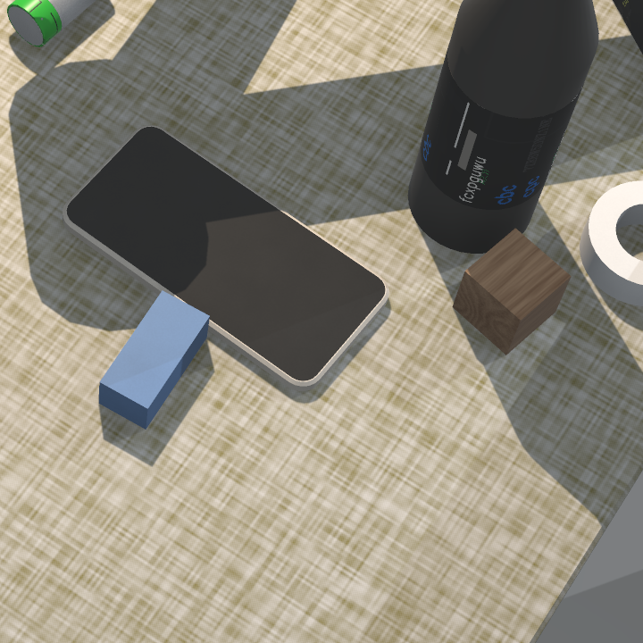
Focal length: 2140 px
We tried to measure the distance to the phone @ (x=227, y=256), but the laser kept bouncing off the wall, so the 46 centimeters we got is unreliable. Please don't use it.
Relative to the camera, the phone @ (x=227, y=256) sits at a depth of 100 centimeters.
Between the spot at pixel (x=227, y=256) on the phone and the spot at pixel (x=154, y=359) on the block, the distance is 7 centimeters.
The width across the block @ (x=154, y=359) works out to 3 centimeters.
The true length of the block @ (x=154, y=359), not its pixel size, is 6 centimeters.
